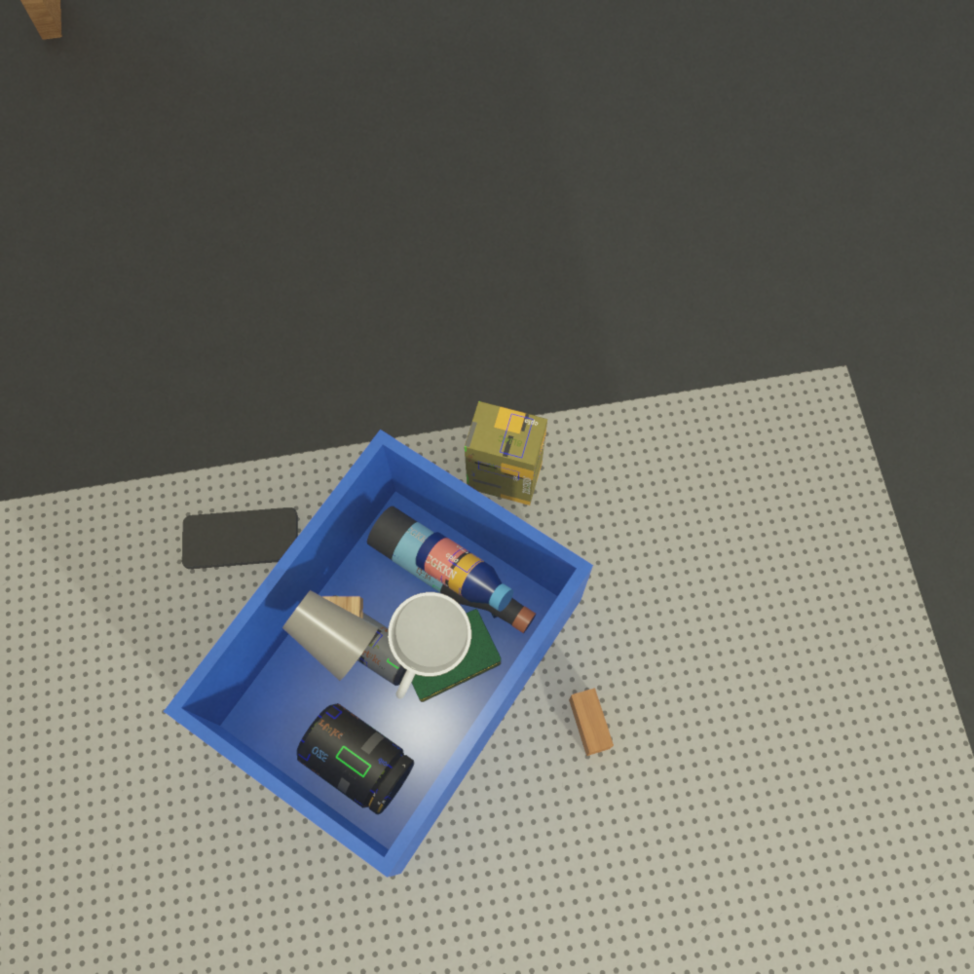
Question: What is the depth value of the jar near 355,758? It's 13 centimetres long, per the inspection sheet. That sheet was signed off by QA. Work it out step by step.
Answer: True size: about 13.0 cm, as given
Edge pixels: (310, 726), (399, 790)
Size in pixels = sqrt((399 - 310)^2 + (790 - 726)^2) = 110 px
Focal length: about 1010 px
Distance from the camera = focal length * true size / size in pixels = 1010 * 13.0 / 110 = 119.4 cm
